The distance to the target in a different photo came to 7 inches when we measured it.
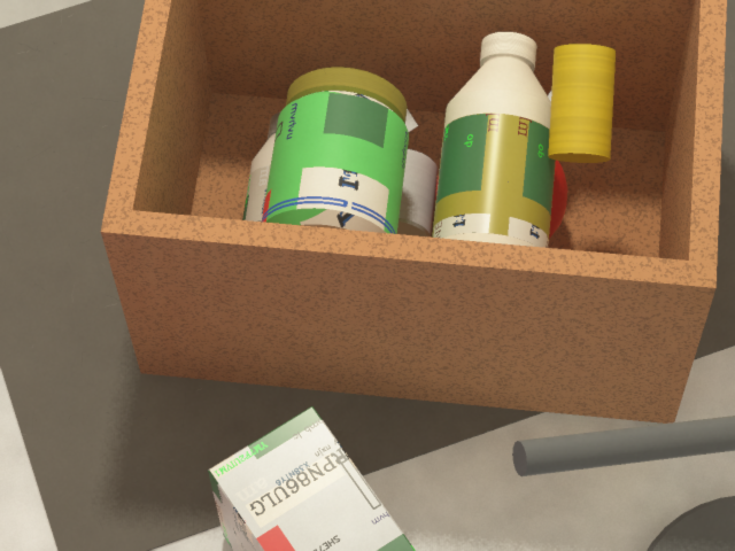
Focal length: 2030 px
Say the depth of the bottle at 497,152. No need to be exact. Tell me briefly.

41 inches.

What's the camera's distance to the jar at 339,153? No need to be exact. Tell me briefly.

41 inches, roughly.

